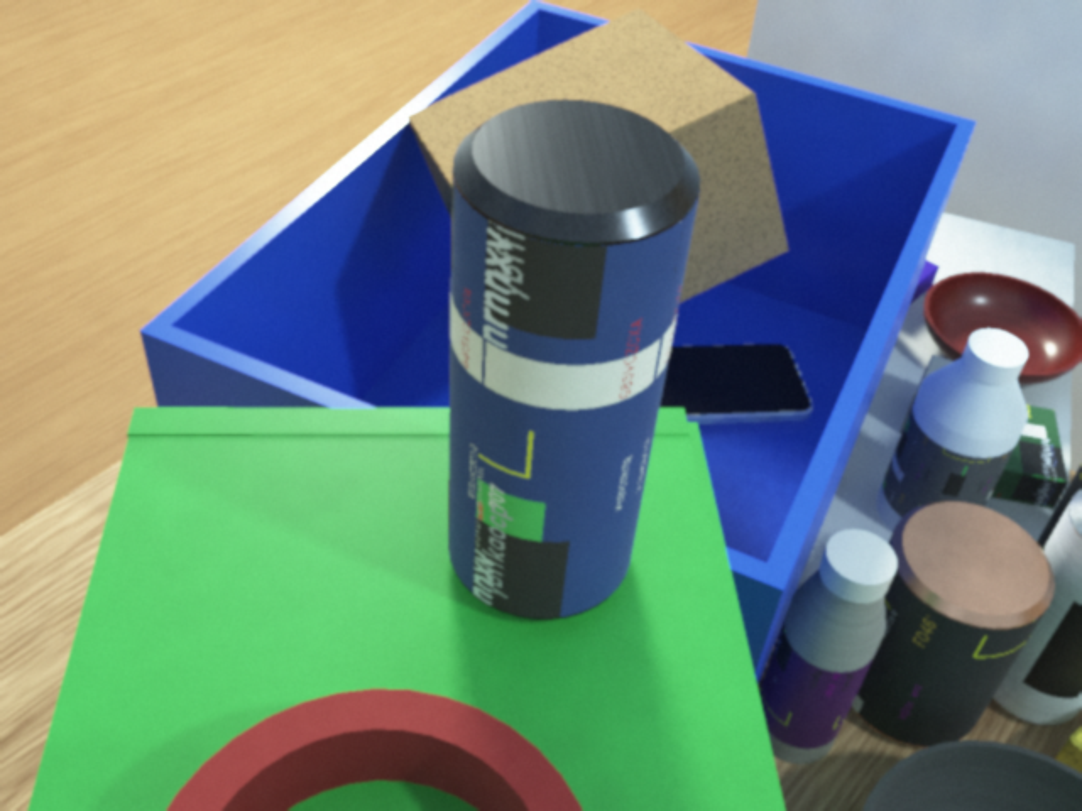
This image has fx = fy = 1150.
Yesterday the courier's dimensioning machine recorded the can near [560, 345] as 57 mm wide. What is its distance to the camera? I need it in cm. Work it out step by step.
Actual size ~ 5.7 cm (as stated)
Edge pixels: (449, 358), (666, 361)
Size in the image = sqrt((666 - 449)**2 + (361 - 358)**2) = 217 px
Depth = focal length * actual size / size in the image = 1150 * 5.7 / 217 = 30.2 cm
